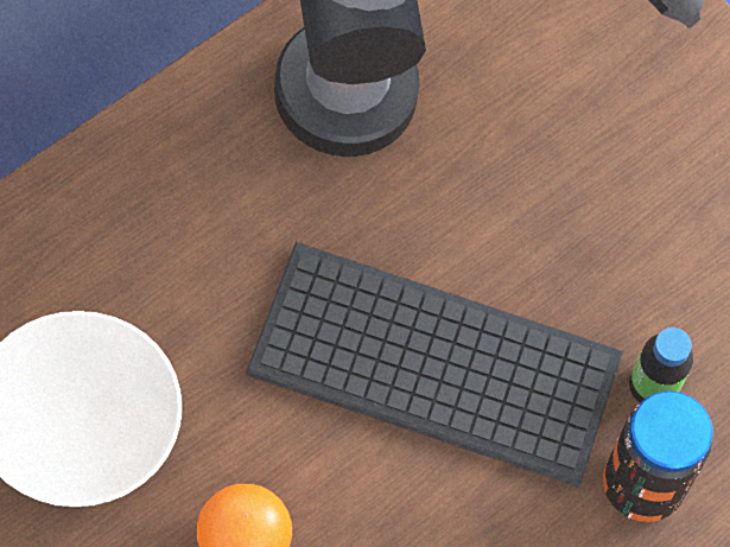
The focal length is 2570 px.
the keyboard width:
0.13m.
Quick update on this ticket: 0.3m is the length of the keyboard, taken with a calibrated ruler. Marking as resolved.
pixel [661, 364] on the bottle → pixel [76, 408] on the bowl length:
0.5m.
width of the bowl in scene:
0.17m.
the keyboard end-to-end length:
0.3m.
